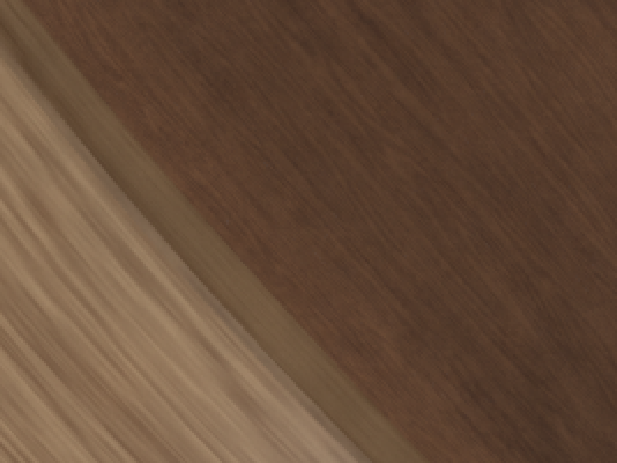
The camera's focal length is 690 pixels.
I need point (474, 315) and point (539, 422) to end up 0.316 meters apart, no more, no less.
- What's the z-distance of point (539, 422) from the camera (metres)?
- 1.135 meters
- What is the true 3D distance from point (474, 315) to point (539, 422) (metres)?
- 0.233 meters
